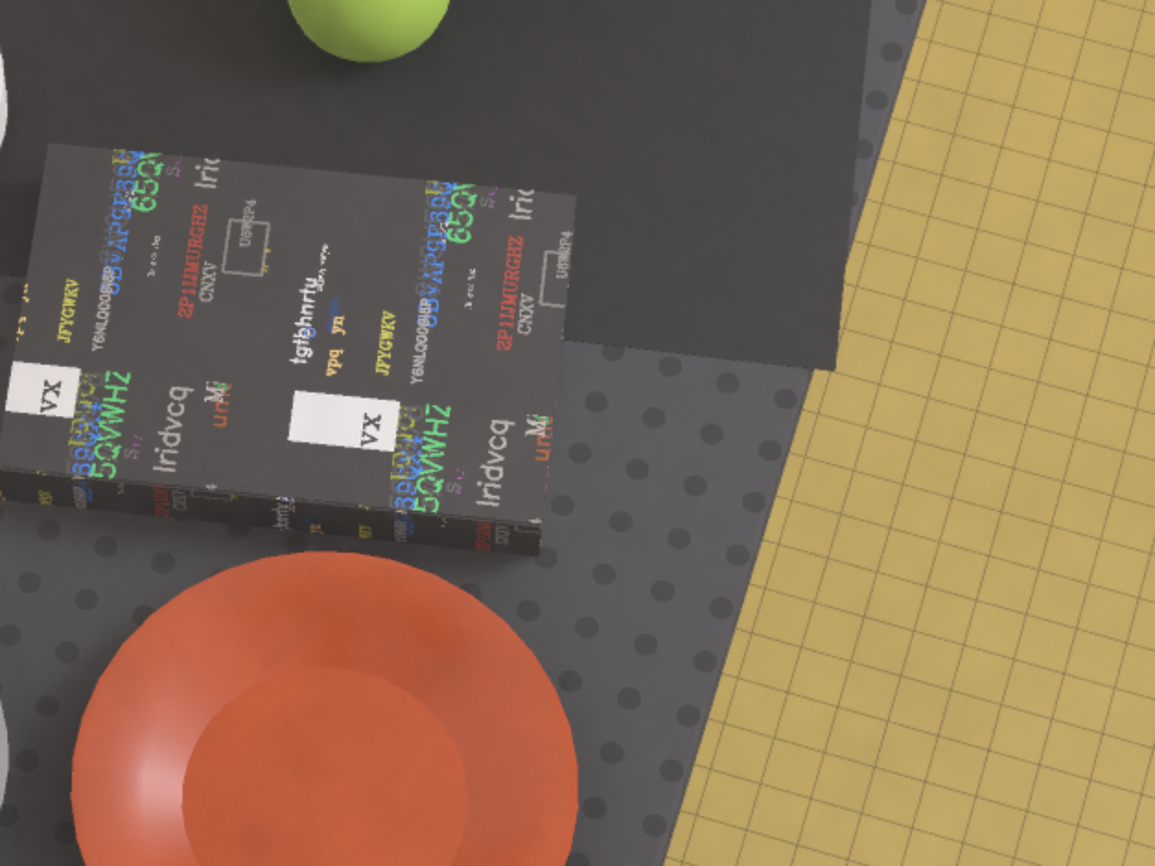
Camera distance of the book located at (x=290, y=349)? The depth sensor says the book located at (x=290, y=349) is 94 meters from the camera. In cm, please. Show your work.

94 meters can't be right, so I'll go by the picture.
True size ≈ 21.0 cm
Endpoints: (21, 319), (558, 376)
Size in pixels = √((558 − 21)² + (376 − 319)²) = 540 px
Focal length ≈ 5220 px
Depth = focal length × true size ÷ size in pixels = 5220 × 21.0 ÷ 540 = 203.0 cm
